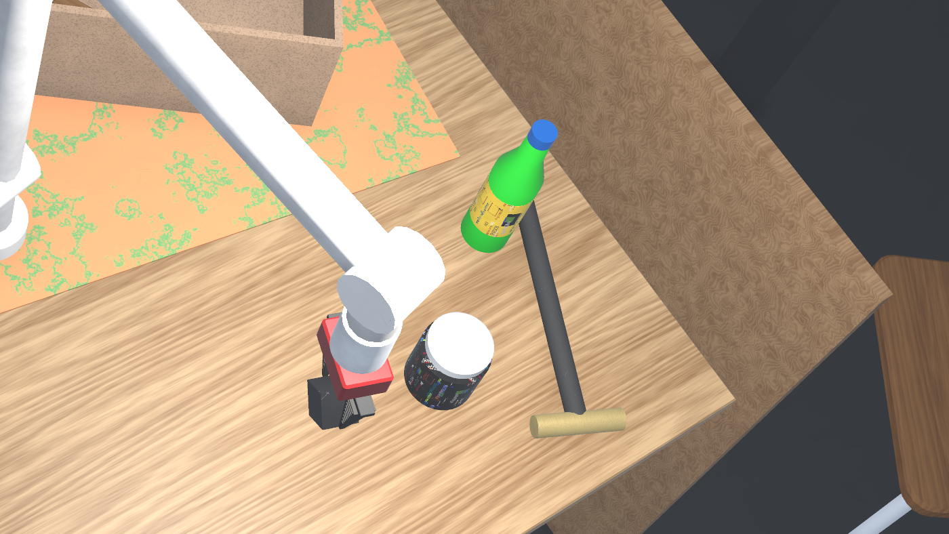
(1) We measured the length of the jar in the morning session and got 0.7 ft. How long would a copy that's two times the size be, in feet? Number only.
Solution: 1.4
